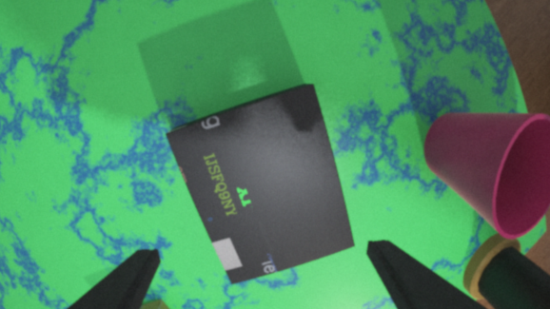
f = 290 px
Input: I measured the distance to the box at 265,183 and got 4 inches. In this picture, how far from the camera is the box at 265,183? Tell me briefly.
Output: The depth of the box at 265,183 is 4 inches.
